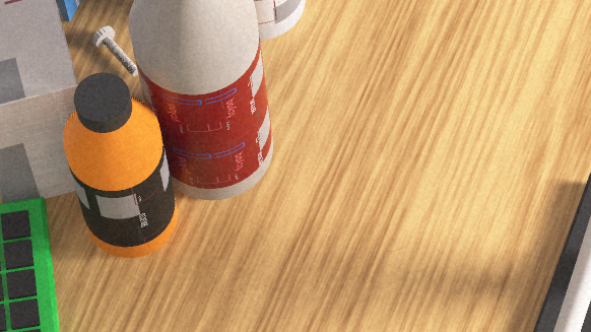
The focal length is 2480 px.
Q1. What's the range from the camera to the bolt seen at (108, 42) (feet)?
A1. About 4.9 feet from the camera.

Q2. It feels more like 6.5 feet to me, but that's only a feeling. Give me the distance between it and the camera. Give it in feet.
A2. Roughly 4.9 feet from the viewpoint.

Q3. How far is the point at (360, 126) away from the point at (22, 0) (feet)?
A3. It comes to 0.7 feet.

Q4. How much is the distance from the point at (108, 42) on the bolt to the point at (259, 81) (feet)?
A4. The distance is about 0.5 feet.

